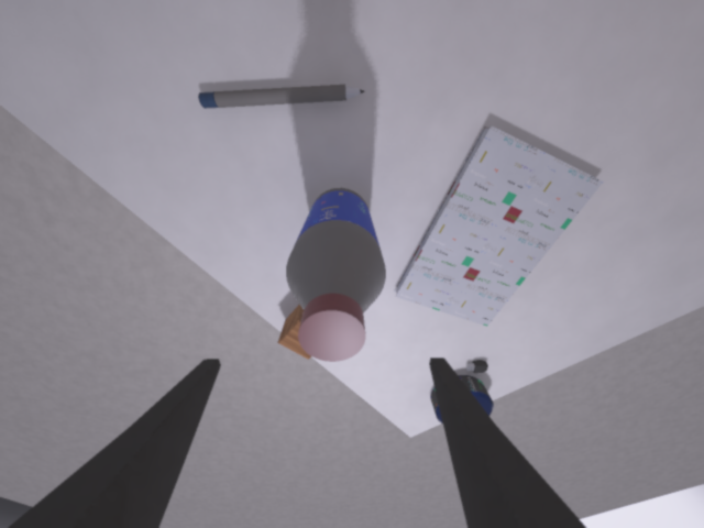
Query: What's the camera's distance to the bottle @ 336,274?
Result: Around 130 mm.
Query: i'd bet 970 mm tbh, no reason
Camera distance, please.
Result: Around 130 mm.
